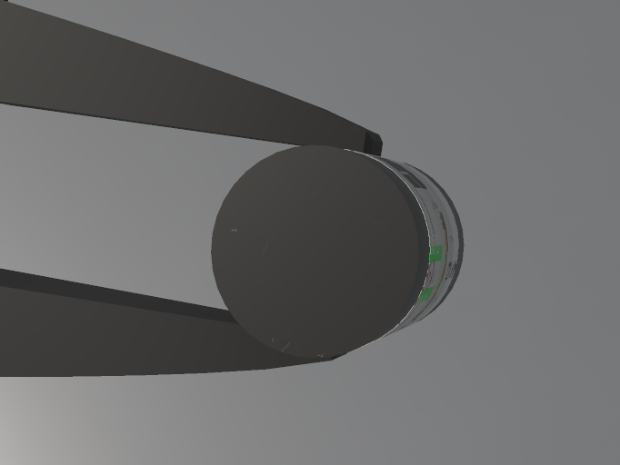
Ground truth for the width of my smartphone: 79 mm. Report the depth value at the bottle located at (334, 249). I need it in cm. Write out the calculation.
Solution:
True size: about 4.1 cm
Edge pixels: (292, 147), (376, 339)
Size in the image = sqrt((376 - 292)^2 + (339 - 147)^2) = 210 px
Focal length: about 1510 px
Depth = focal length * true size / size in the image = 1510 * 4.1 / 210 = 29.5 cm
